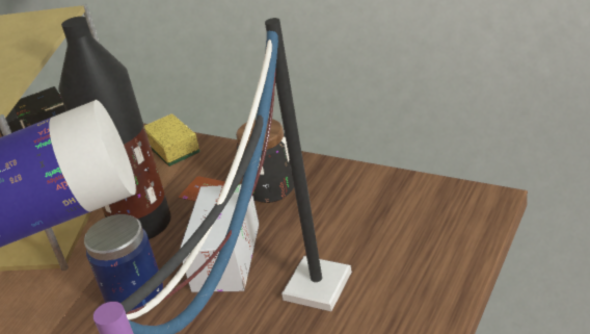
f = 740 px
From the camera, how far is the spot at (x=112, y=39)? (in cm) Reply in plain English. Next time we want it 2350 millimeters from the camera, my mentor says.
Measured from the camera, the spot at (x=112, y=39) is 317.9 cm away.
